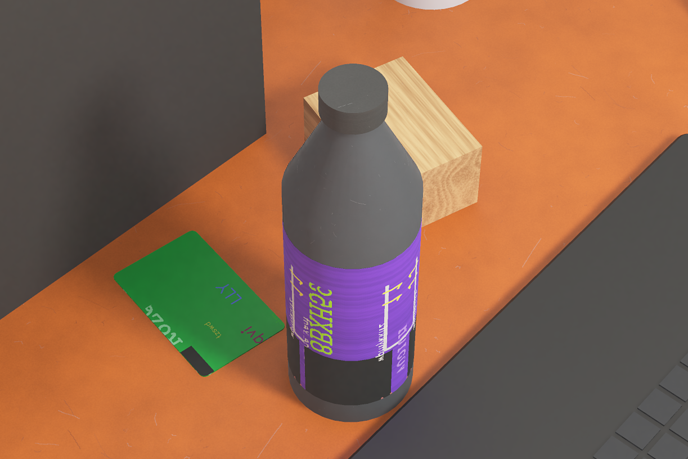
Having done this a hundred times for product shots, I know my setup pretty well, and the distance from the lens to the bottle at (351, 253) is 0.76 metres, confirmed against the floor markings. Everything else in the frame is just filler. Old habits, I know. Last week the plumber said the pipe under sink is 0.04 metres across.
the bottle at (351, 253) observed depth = 0.76 metres
